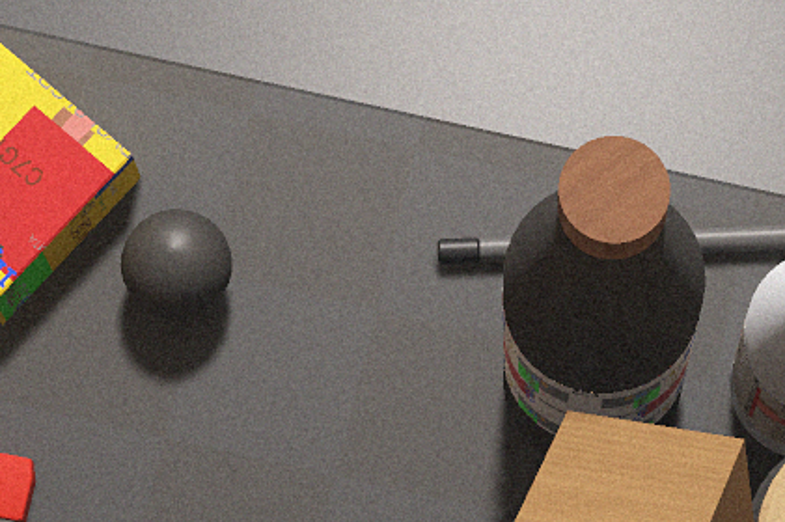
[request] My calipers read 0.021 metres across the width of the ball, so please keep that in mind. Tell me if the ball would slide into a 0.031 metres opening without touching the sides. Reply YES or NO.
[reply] YES
